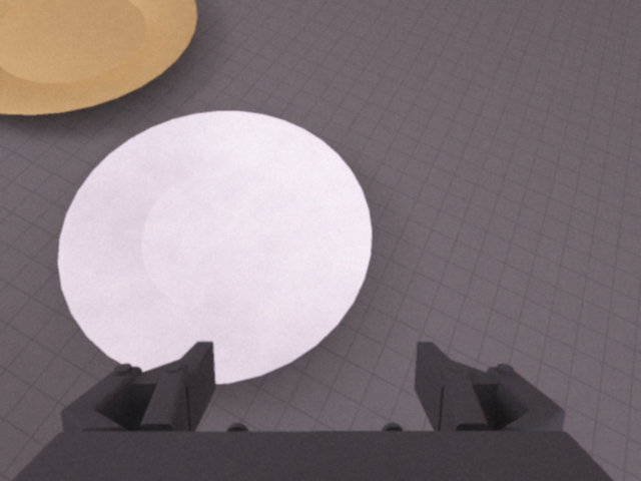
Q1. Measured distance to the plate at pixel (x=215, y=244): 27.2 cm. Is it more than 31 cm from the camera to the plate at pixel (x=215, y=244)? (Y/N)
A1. N

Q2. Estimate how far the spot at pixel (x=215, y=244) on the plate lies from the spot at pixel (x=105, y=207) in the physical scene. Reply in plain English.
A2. I get 8.5 cm.

